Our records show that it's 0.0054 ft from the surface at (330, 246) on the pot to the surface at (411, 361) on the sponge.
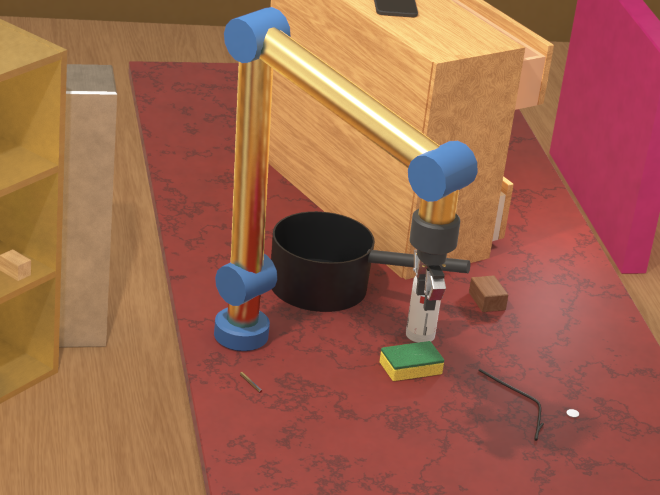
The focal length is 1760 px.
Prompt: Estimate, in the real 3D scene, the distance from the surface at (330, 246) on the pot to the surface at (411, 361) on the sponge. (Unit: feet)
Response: 0.0054 ft can't be right. It looks like about 1.1 ft.

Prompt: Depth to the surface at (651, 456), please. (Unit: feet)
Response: 8.7 ft

